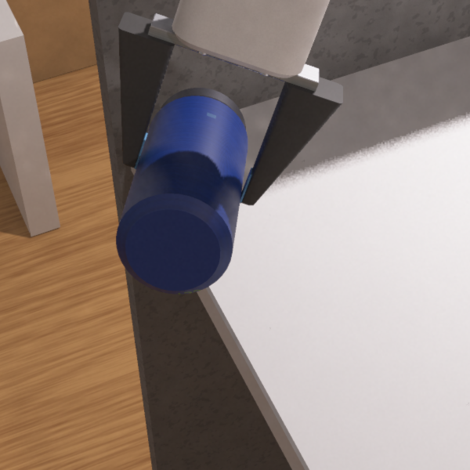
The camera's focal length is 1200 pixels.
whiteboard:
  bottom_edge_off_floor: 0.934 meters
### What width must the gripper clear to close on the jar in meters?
0.059 meters

